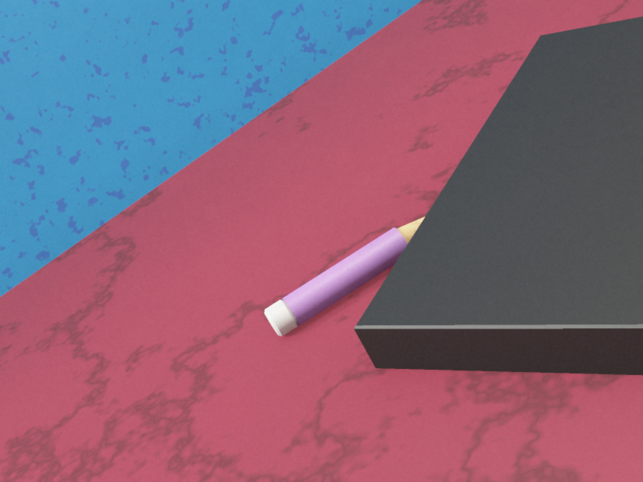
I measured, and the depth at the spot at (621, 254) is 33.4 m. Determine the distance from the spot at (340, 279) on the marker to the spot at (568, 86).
roughly 12.2cm
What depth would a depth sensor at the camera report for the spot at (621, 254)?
It looks closer to 33.4cm, so I'd double-check that 33.4 m.
